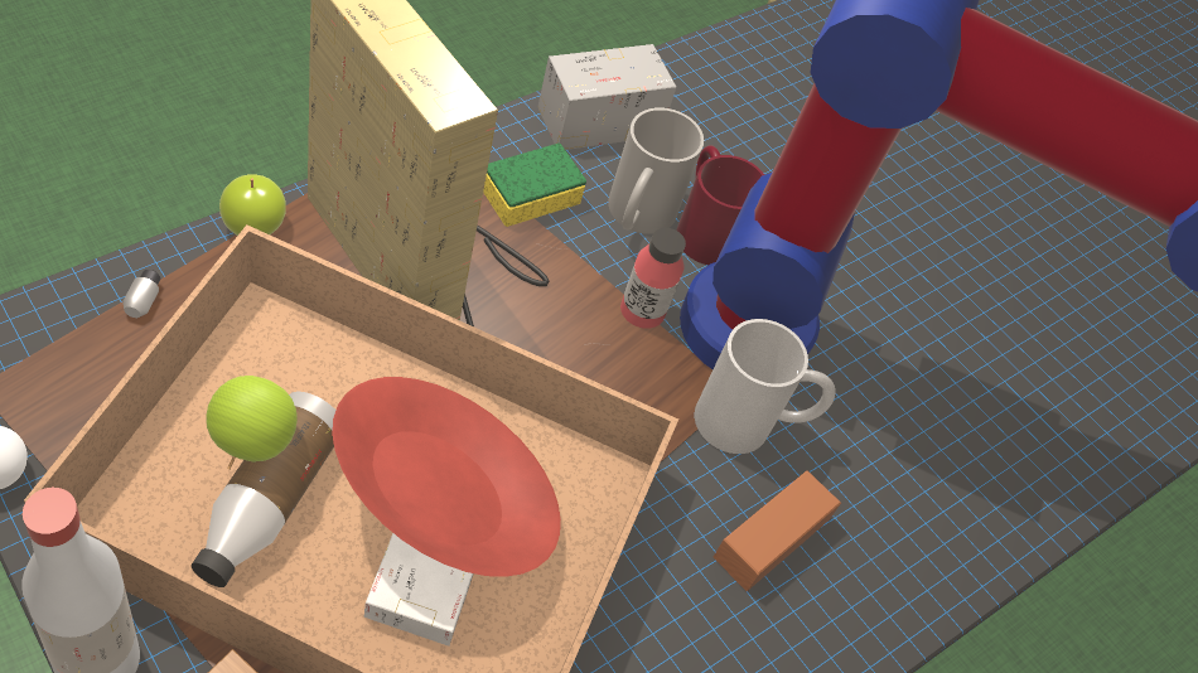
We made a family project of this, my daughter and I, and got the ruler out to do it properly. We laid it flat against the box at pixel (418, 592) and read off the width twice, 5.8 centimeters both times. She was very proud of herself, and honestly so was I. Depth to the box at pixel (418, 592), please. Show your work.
True span ≈ 5.8 cm, as given
Endpoints: (377, 574), (464, 604)
Apparent span = √((464 - 377)² + (604 - 574)²) = 92 px
Focal length ≈ 1250 px
Distance from the camera = focal length · true span / apparent span = 1250 · 5.8 / 92 = 78.8 cm
